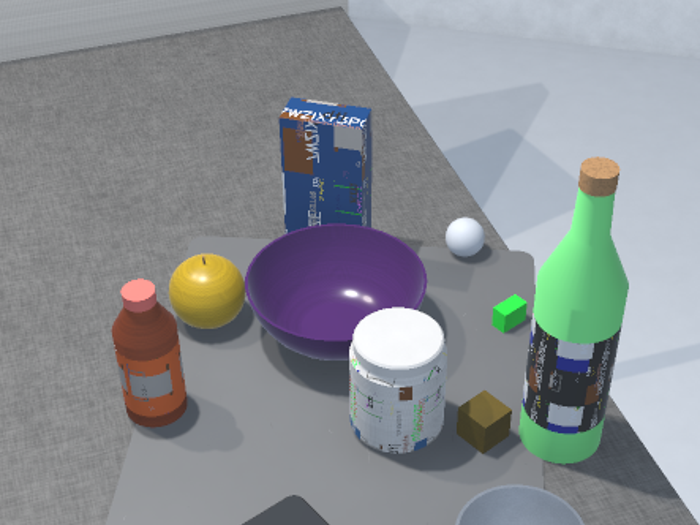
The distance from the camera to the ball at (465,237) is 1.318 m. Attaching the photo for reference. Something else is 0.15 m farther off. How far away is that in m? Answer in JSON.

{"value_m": 1.468}

